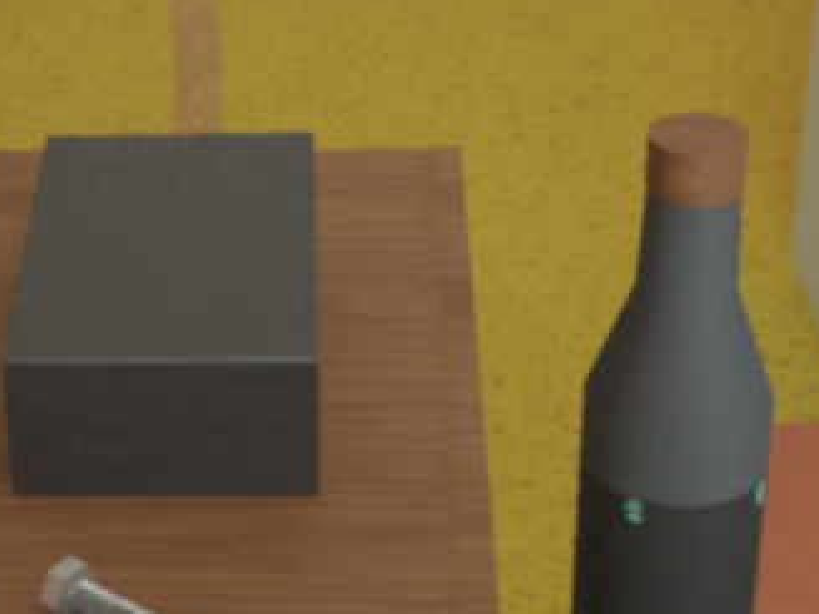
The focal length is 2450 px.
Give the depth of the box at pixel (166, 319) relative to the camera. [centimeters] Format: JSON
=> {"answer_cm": 58.7}
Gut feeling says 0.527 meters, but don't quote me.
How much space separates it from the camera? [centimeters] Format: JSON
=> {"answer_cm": 58.7}
